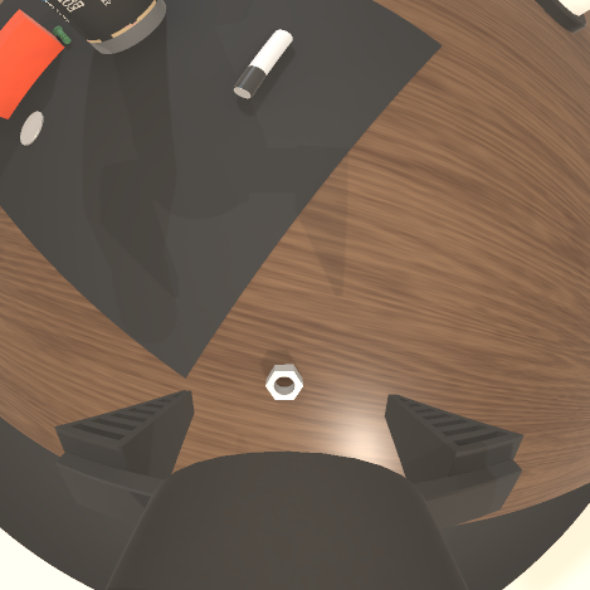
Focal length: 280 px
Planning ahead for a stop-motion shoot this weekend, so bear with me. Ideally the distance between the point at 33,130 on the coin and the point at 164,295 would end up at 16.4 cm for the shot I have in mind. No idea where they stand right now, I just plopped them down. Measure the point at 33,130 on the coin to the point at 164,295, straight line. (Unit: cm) 16
